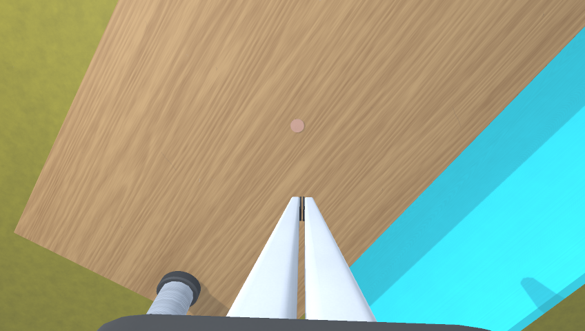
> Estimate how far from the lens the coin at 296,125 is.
46.2 cm
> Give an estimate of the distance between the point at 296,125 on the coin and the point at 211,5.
23 cm
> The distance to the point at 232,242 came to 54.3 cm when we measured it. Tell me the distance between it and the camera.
54.3 cm
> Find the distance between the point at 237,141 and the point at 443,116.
37.3 cm
